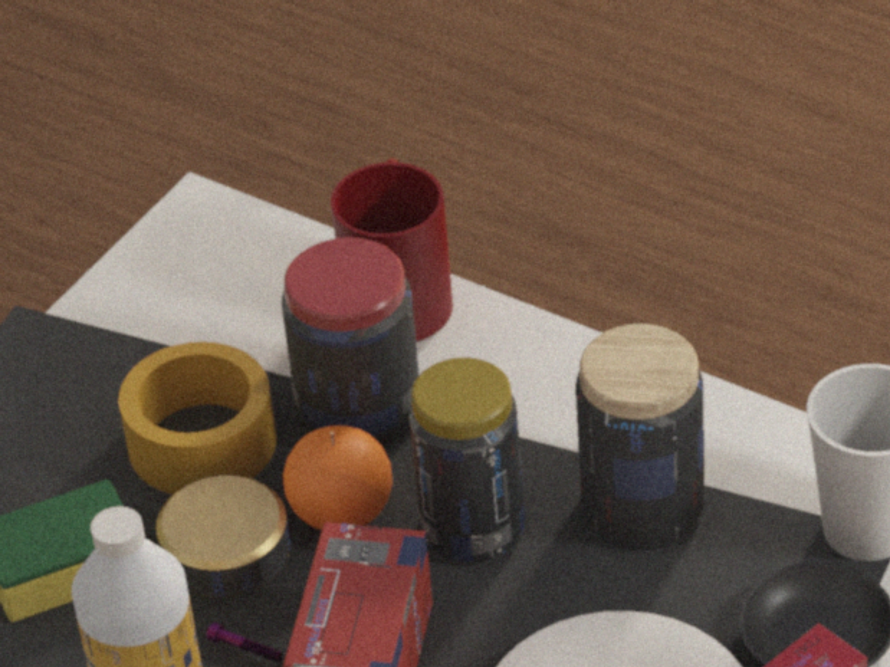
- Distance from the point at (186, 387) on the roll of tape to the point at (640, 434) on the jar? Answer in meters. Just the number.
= 0.36
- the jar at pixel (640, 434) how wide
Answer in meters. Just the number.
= 0.08
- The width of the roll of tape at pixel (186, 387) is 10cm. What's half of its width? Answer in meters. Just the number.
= 0.05
